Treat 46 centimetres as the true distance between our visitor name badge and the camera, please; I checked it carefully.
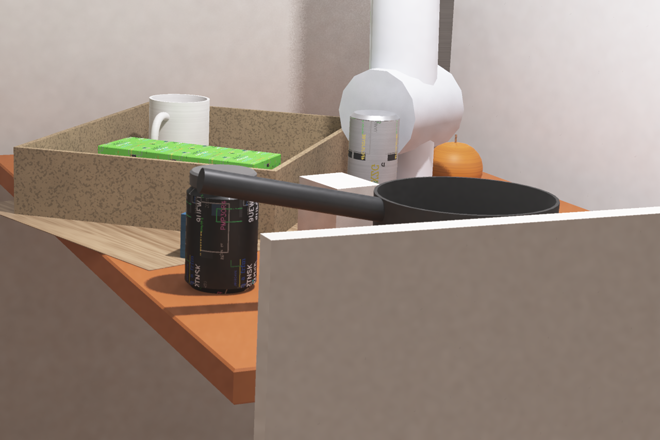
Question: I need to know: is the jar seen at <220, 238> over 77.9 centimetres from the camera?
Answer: yes

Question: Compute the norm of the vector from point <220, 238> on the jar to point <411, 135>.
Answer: Close to 33.5 centimetres.

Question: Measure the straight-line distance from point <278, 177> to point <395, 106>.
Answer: 15.7 centimetres

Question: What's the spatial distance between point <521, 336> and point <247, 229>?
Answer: Around 30.2 centimetres, point to point.

